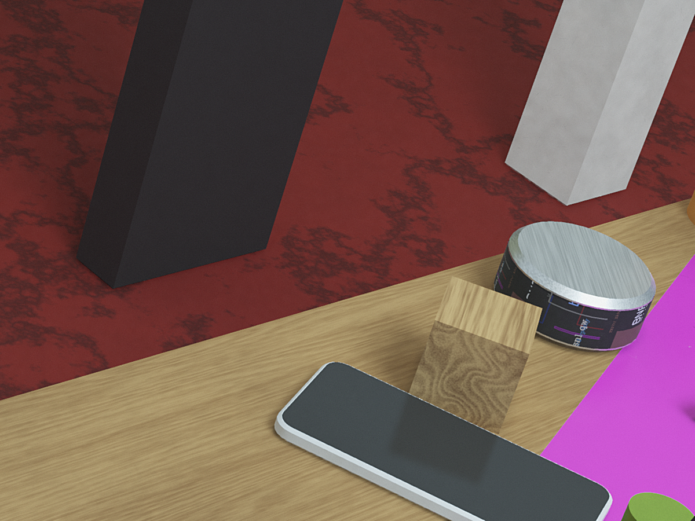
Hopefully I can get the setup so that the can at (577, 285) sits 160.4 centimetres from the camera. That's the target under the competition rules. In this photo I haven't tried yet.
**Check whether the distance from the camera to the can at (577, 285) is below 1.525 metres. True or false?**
true

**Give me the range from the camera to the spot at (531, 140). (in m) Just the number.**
3.024

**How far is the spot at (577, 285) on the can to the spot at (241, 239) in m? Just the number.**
1.418

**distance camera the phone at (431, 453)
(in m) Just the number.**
1.115

